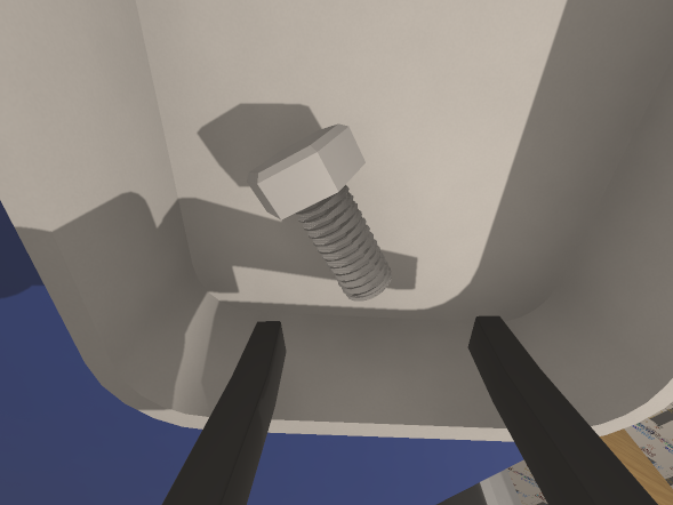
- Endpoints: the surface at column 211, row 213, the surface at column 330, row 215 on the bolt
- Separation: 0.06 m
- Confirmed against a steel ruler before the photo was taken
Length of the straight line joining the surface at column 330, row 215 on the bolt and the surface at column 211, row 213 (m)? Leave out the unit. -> 0.06
